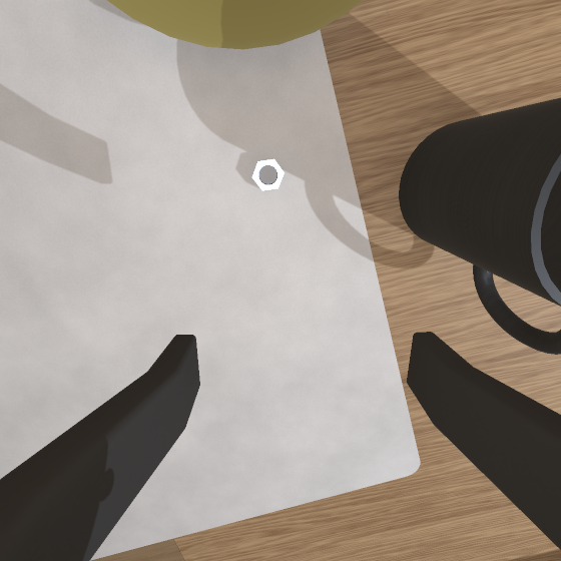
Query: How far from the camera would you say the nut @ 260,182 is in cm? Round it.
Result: Somewhere near 19 centimeters.
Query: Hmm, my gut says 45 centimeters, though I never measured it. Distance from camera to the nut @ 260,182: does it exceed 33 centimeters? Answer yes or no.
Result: no
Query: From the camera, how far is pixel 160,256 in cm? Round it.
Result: Estimated at 21 centimeters.
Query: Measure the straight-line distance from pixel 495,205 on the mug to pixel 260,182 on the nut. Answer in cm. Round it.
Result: Roughly 12 centimeters in a straight line.
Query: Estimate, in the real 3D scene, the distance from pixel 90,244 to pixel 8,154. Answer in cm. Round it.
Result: Around 6 centimeters.
